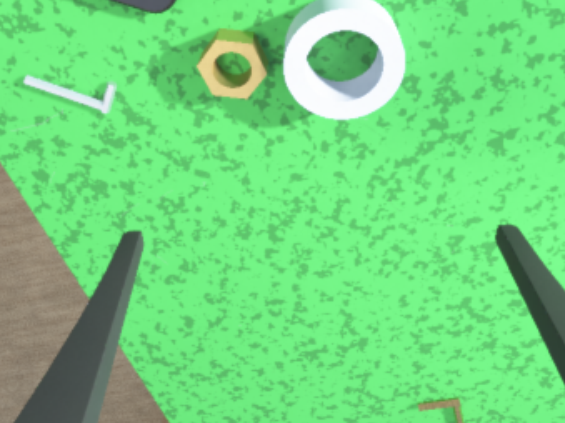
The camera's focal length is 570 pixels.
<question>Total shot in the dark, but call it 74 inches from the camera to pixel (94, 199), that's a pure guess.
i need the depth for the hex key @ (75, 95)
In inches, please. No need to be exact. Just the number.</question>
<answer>10</answer>
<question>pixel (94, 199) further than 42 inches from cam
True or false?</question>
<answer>false</answer>
